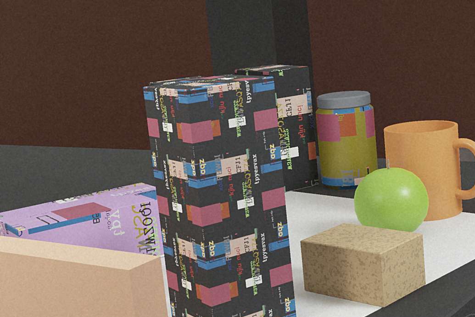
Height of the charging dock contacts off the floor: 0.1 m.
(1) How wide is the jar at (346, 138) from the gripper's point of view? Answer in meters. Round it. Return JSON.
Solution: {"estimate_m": 0.07}
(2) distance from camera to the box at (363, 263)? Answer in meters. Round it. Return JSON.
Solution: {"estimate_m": 0.71}
